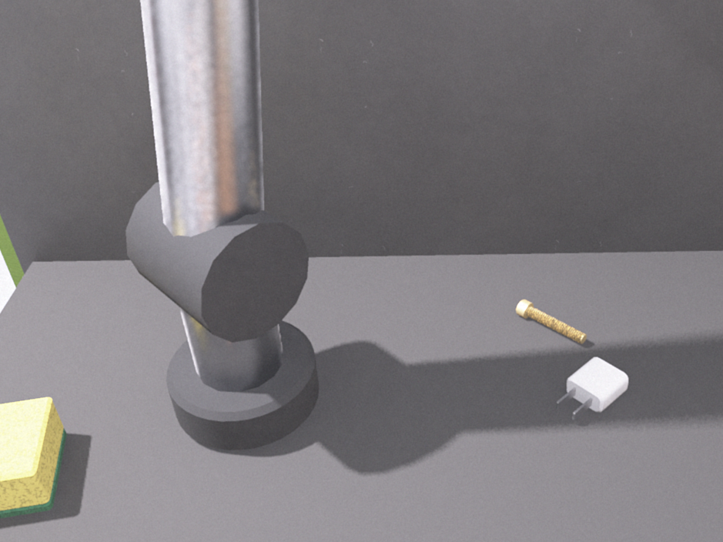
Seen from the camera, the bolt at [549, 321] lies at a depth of 57.7 cm.
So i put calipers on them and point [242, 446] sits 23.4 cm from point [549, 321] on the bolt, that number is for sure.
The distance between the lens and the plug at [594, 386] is 51.4 cm.
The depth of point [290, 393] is 50.4 cm.
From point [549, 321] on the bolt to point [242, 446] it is 23.4 cm.
